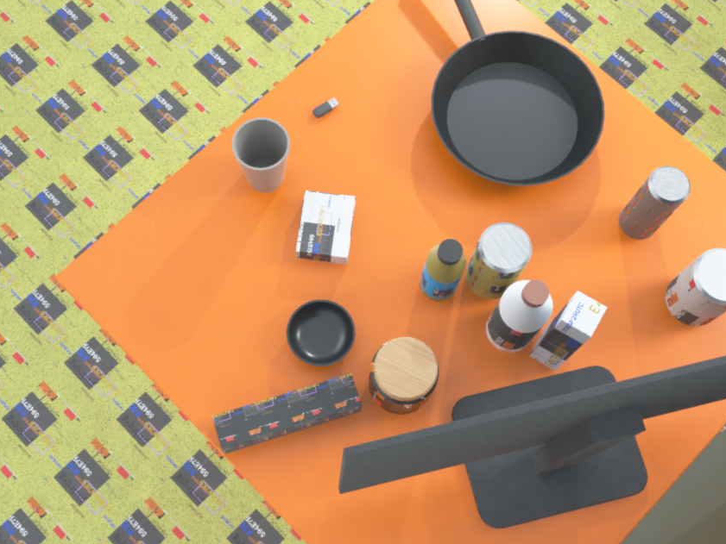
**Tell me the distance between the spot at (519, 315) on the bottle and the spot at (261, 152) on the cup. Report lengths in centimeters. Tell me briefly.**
About 42.9 cm apart.

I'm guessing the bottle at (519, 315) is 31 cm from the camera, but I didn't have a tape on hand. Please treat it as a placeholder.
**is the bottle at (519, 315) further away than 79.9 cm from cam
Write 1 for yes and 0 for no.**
1

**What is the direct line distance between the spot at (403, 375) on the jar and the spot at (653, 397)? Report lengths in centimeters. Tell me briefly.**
~31.6 cm

